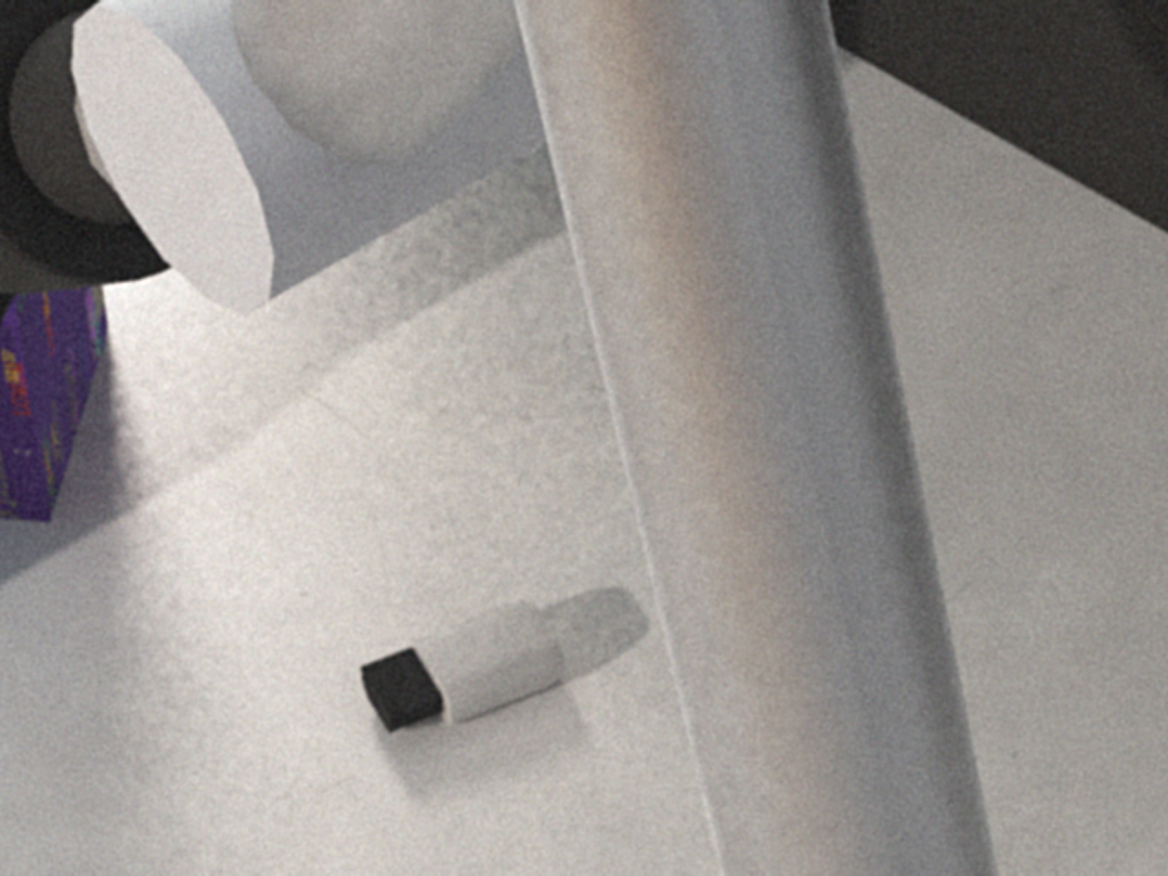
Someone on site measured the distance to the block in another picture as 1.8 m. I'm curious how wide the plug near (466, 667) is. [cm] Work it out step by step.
Distance from the camera ≈ 159.6 cm
Edge pixels: (447, 628), (479, 712)
Size in the image = √((479 − 447)² + (712 − 628)²) = 90 px
Focal length ≈ 5260 px
Actual size = distance from the camera × size in the image / focal length = 159.6 × 90 / 5260 = 2.7 cm
